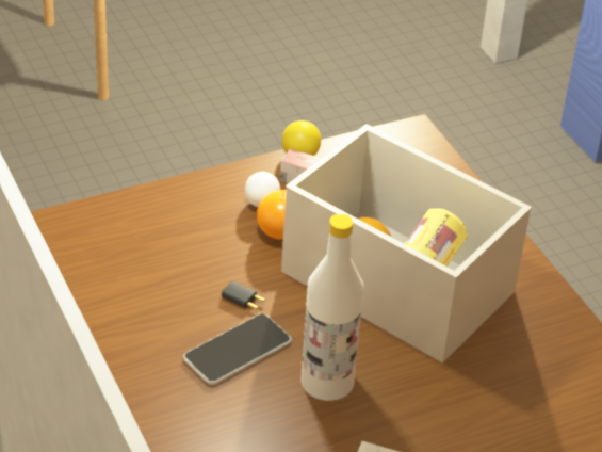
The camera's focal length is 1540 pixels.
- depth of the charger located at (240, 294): 2.3 m
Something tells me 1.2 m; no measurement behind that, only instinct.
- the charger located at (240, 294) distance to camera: 2.3 m
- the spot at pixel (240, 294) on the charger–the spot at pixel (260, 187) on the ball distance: 0.2 m
